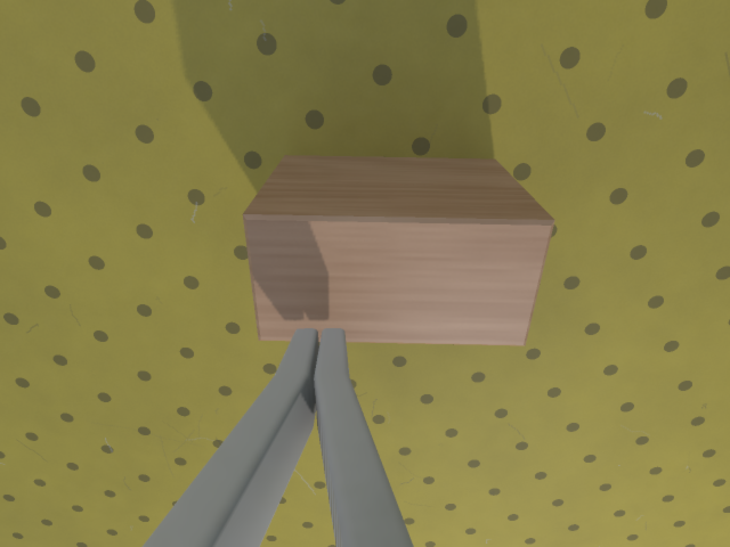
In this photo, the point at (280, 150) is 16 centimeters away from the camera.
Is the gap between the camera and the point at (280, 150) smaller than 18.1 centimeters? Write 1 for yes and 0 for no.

1

